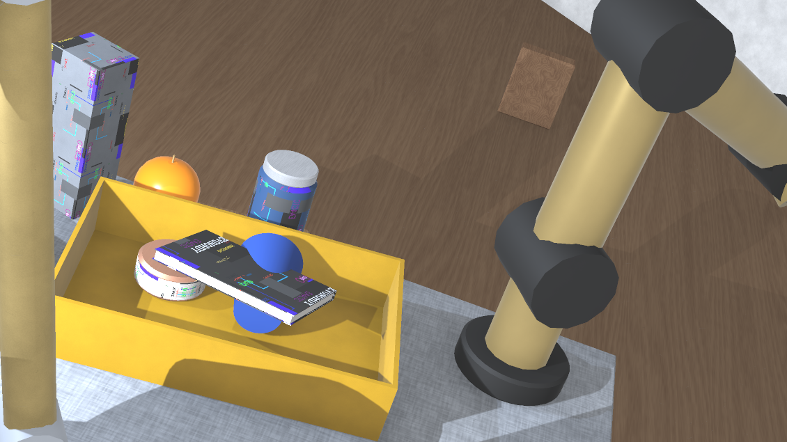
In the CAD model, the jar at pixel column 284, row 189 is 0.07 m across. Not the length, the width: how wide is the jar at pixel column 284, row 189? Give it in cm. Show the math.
True size = 7.0 cm (as stated)
Answer: 7.0 cm
